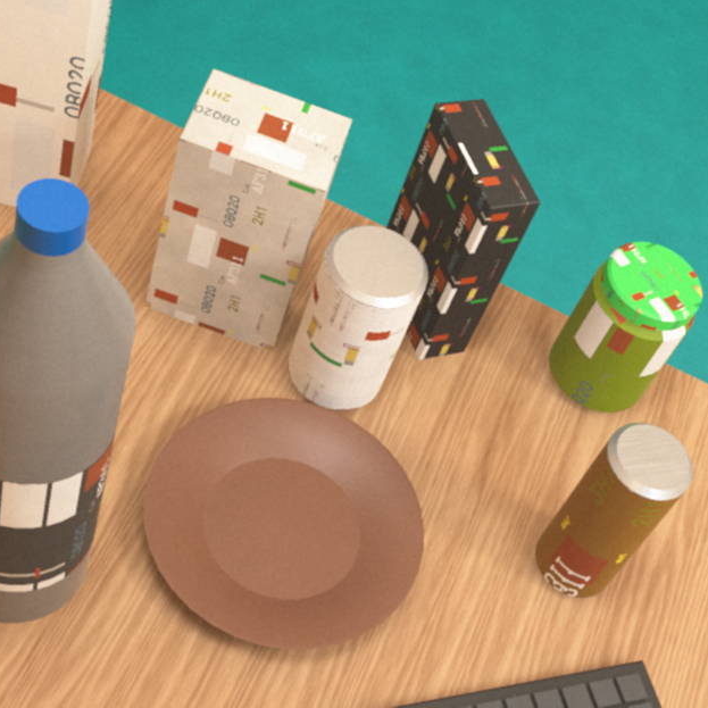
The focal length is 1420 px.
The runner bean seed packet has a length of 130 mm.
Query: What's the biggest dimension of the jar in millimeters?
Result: 125
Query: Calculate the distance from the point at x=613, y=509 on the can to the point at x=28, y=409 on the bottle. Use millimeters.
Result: 361
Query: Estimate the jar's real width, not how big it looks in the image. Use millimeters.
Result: 70
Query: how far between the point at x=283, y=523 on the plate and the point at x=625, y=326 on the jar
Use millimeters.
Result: 260
